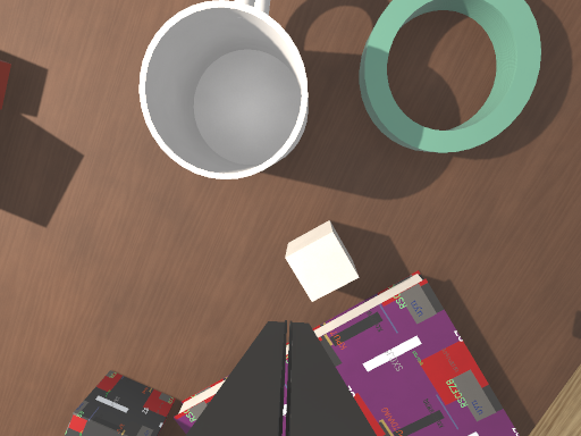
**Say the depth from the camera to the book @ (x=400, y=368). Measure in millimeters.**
Approx. 262 millimeters.

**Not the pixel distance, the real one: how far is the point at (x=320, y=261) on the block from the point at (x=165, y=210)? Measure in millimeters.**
Approx. 122 millimeters.

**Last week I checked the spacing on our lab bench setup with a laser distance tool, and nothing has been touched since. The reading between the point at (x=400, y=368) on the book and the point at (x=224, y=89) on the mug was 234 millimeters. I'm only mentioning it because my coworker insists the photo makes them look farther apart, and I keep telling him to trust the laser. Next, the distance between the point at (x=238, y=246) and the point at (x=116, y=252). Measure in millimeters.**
Approx. 95 millimeters.

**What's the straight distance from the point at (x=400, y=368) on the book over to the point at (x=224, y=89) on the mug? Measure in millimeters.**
234 millimeters.

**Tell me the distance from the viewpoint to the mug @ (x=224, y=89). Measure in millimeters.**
Approx. 241 millimeters.

